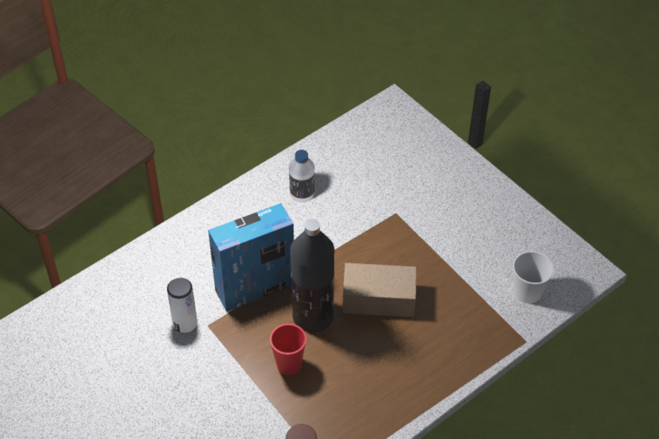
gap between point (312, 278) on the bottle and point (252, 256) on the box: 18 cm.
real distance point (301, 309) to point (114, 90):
224 cm.
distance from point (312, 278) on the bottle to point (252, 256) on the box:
18 cm.
